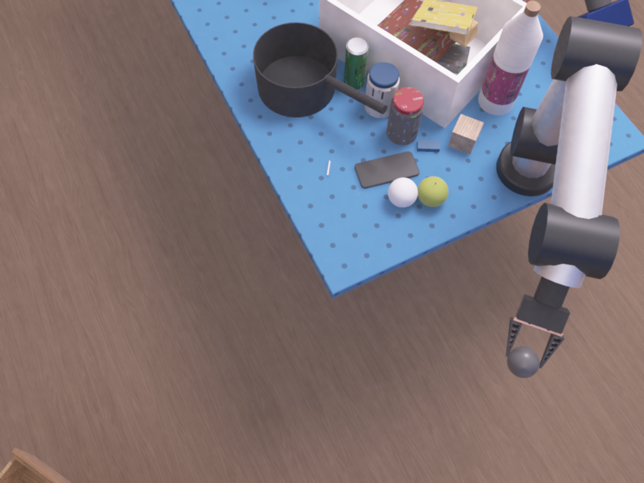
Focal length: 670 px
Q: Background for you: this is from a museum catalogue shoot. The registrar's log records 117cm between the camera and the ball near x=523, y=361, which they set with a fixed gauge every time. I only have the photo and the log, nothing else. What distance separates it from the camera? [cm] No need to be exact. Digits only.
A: 117
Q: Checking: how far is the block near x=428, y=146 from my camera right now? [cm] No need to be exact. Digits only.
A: 157
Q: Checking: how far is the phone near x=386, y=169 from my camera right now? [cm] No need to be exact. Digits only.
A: 155
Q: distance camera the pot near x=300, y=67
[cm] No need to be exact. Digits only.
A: 168
